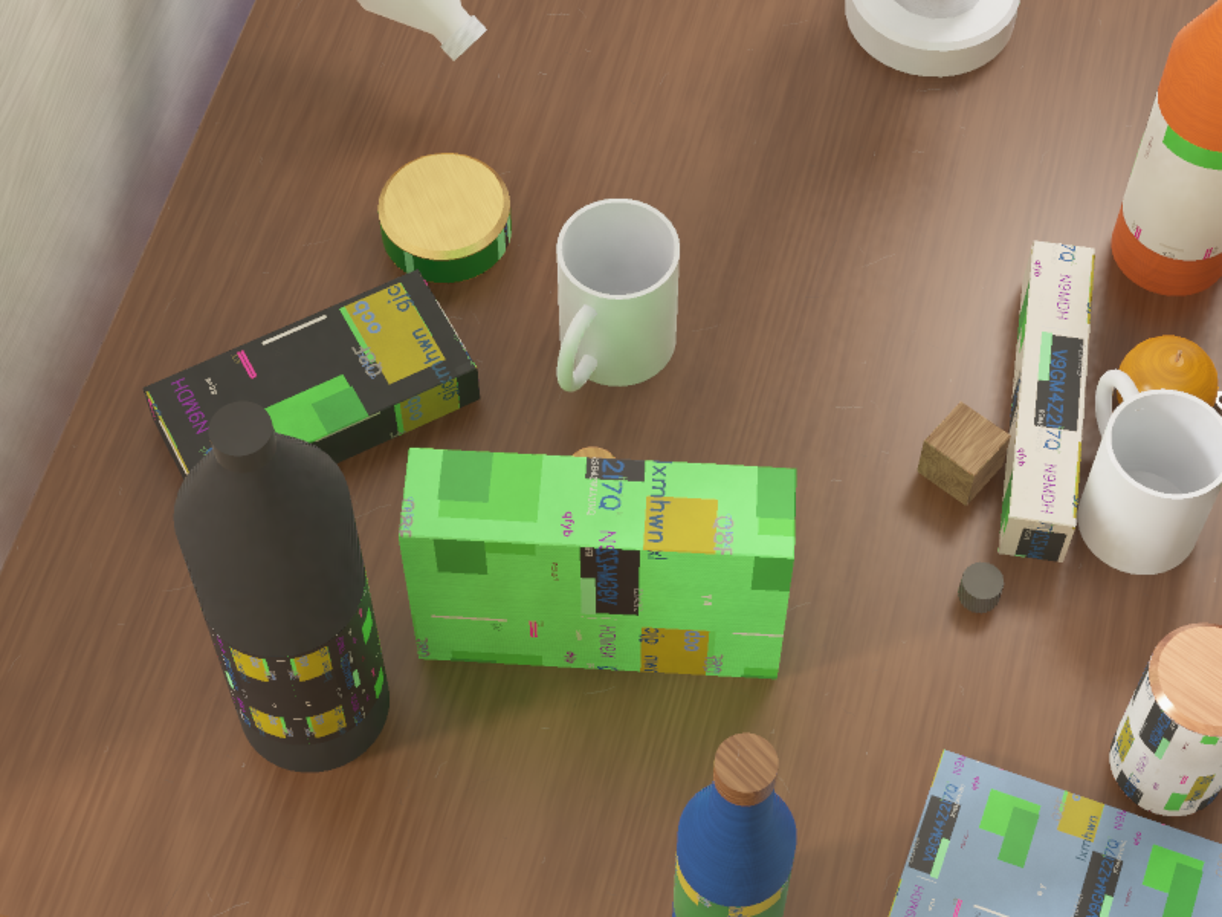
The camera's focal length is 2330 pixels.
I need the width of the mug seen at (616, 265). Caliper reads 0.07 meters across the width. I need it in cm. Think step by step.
Real size: about 7.0 cm (from the question)
So the width is 7.0 cm.
